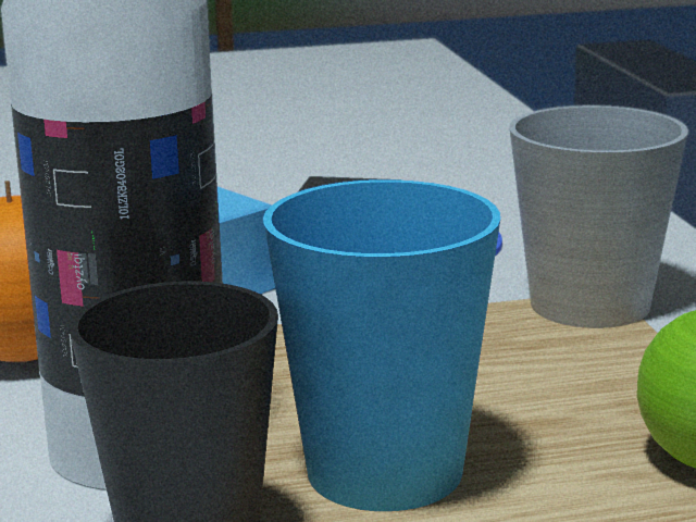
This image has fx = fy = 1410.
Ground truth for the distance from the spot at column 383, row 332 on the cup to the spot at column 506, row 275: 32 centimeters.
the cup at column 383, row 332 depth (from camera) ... 58 centimeters
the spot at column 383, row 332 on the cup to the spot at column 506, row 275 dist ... 32 centimeters
